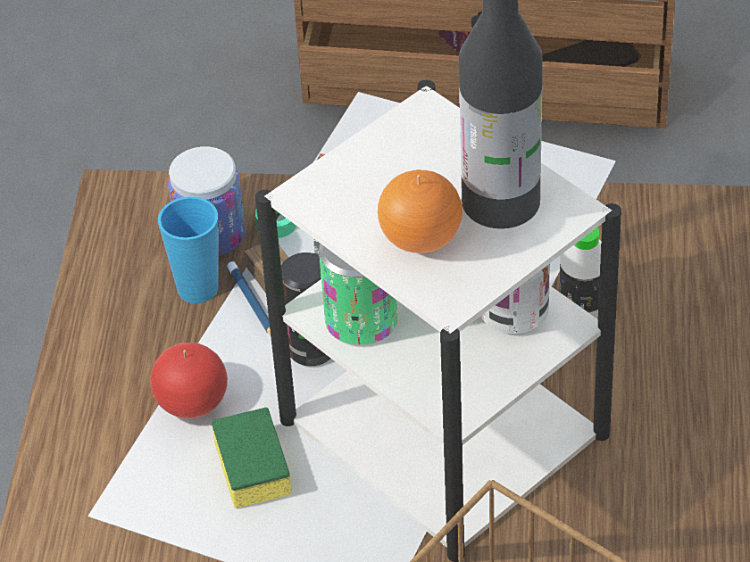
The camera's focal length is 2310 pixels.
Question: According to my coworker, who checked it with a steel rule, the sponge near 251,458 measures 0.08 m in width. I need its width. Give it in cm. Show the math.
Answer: Real size = 8.0 cm (given)
No estimate is needed, so the answer is 8.0 cm.
